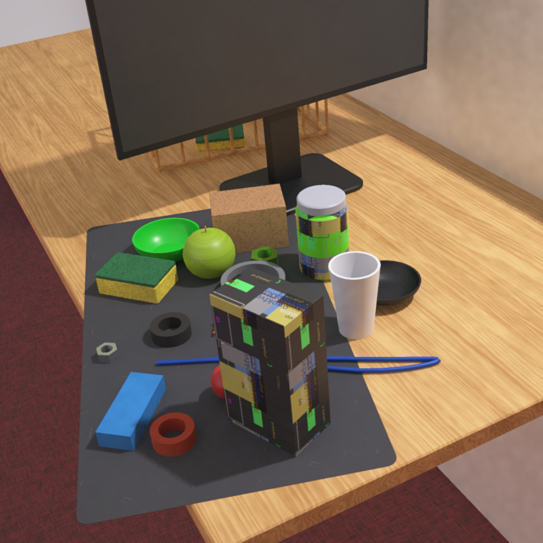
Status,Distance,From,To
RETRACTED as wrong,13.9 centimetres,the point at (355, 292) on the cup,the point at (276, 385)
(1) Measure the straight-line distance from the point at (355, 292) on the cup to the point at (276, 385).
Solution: 21 centimetres.
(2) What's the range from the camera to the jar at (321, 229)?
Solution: 113 centimetres.
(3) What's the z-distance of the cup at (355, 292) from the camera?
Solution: 101.2 centimetres.
